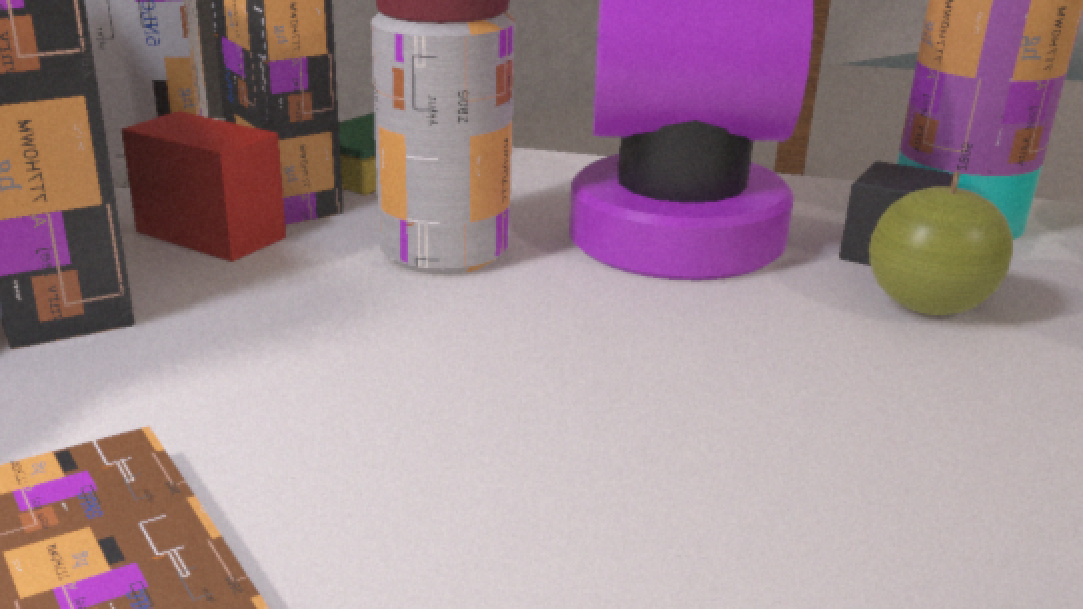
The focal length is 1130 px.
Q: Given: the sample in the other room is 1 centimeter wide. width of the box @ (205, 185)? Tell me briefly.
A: roughly 8.8 centimeters
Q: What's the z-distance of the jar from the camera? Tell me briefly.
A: The jar sits about 55.8 centimeters away.
